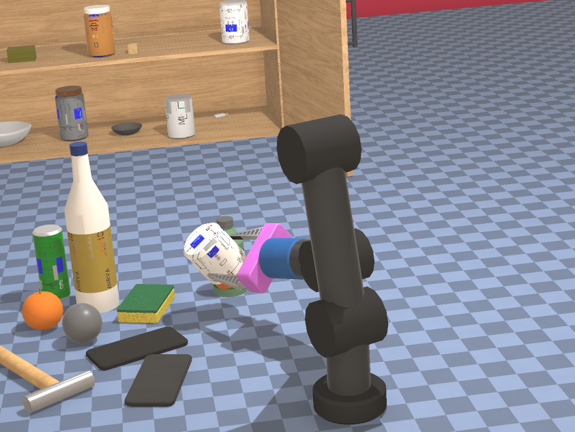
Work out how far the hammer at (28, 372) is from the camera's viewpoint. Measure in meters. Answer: 1.7 metres
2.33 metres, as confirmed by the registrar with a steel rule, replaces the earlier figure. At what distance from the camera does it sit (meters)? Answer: 2.33 metres
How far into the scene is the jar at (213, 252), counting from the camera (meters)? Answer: 2.51 metres
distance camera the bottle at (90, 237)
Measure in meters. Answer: 2.61 metres
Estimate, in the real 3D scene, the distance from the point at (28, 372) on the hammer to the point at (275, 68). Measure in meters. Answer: 2.04 metres
